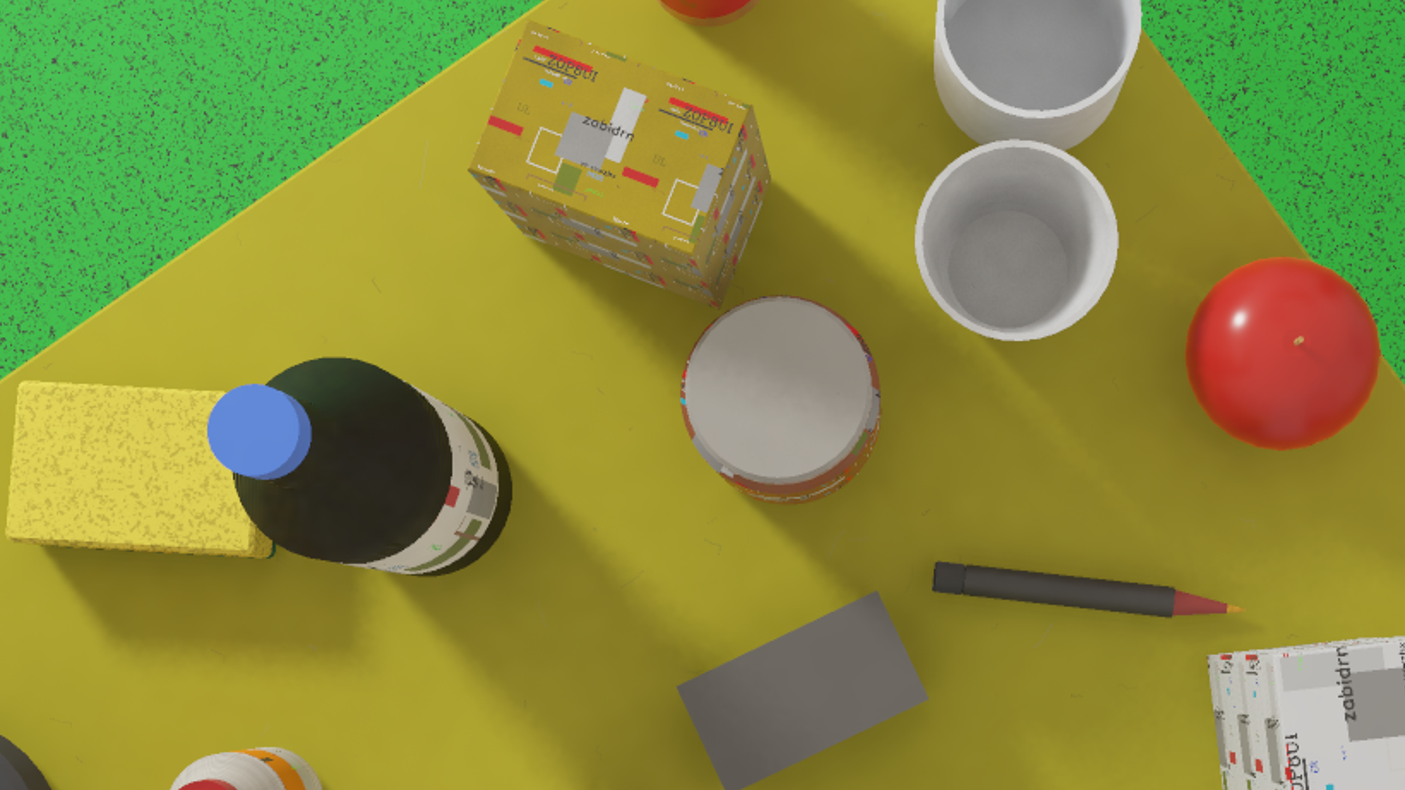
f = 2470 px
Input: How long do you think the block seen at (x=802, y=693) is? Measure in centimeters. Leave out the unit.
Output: 9.4
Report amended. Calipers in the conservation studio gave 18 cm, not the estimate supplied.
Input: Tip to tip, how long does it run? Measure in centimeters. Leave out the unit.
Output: 18
